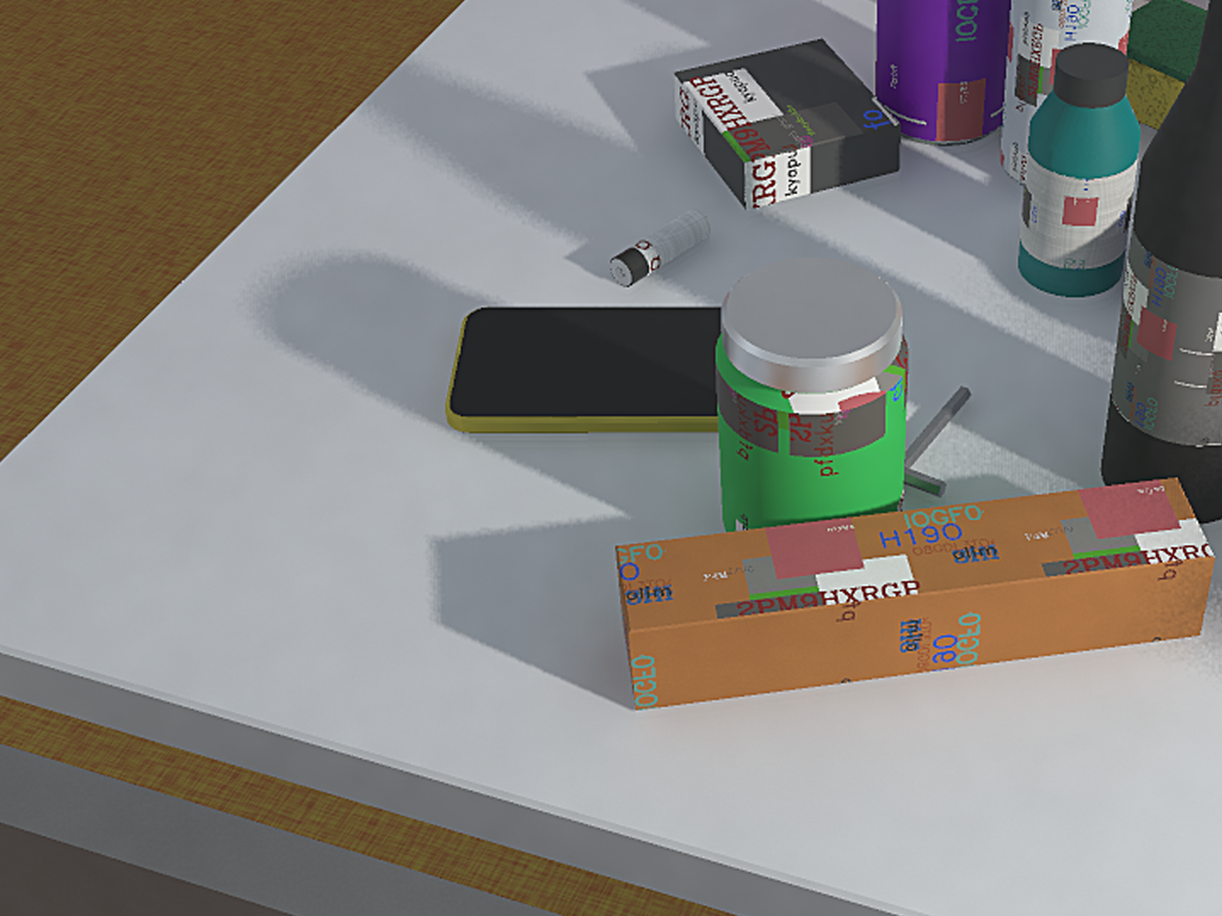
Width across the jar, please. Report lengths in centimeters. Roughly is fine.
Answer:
7
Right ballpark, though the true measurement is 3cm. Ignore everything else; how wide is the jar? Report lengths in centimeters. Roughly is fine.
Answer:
3
